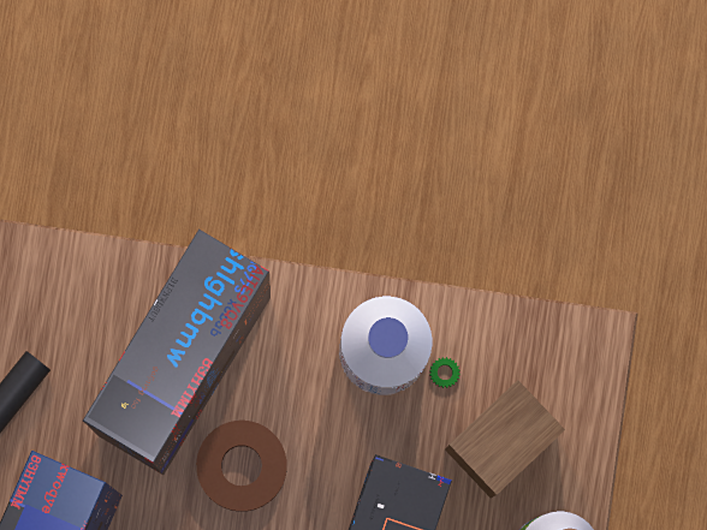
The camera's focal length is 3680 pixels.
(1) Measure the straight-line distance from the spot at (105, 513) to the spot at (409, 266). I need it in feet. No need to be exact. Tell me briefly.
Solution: Around 3 ft, point to point.
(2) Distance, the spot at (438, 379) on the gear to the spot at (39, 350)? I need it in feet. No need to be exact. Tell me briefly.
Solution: It comes to 1 ft.
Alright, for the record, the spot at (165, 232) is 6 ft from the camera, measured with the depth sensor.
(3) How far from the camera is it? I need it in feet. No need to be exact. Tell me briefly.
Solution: Based on your figure, 6 ft.
